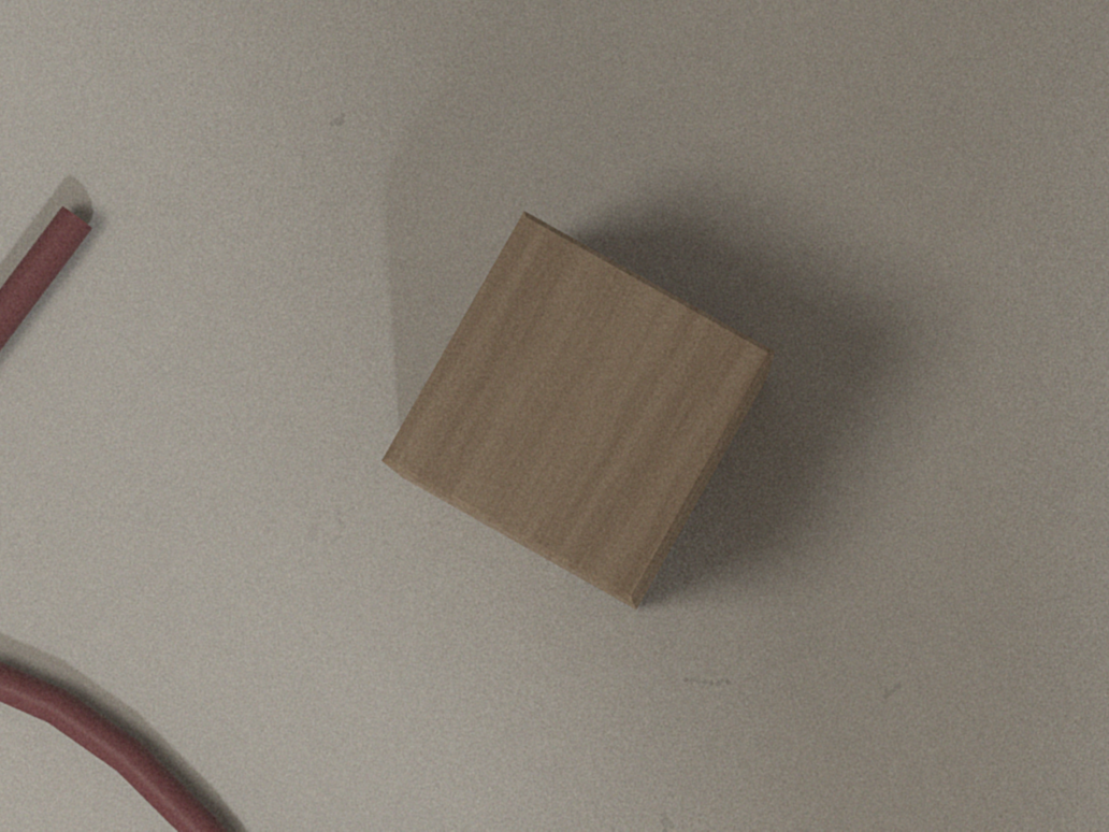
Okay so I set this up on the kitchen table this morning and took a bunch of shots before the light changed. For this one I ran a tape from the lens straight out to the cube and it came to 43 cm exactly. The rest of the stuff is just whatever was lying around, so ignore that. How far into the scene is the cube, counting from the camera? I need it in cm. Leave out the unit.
43

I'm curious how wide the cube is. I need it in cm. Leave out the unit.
3.5

